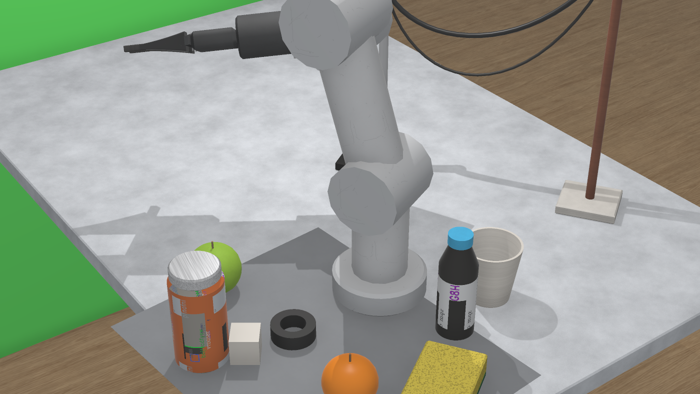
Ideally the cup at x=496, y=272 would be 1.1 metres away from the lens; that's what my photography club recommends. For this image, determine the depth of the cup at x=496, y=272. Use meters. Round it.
1.4 metres.
